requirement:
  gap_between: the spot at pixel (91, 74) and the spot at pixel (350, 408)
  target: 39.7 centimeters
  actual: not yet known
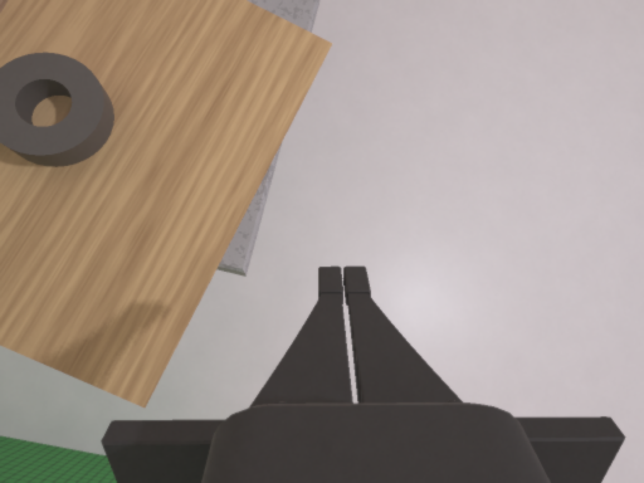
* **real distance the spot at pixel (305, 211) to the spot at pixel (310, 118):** 24.1 centimeters
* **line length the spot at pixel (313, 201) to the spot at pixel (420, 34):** 56.9 centimeters
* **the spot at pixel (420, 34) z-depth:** 110.9 centimeters
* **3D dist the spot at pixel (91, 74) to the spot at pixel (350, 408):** 27.5 centimeters
